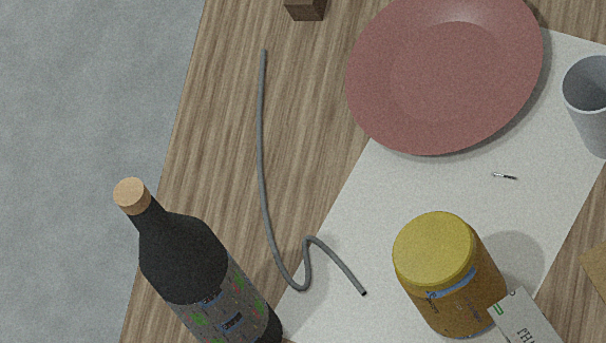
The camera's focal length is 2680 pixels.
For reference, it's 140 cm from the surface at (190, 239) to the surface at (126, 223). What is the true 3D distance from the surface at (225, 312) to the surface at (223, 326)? 2 cm.
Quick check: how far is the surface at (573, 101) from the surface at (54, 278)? 142 cm.
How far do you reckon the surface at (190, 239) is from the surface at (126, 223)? 140 cm.
